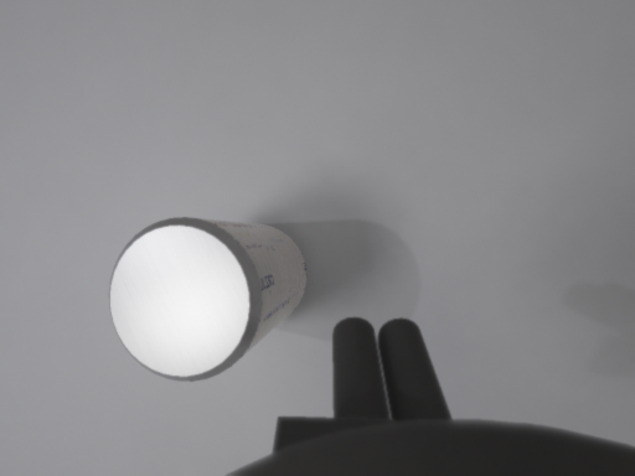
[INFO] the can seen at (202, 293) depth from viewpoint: 0.158m
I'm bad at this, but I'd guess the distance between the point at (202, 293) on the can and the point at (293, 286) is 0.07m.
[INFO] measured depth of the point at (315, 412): 0.262m
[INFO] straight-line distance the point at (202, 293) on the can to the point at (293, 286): 0.069m
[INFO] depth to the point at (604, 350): 0.231m
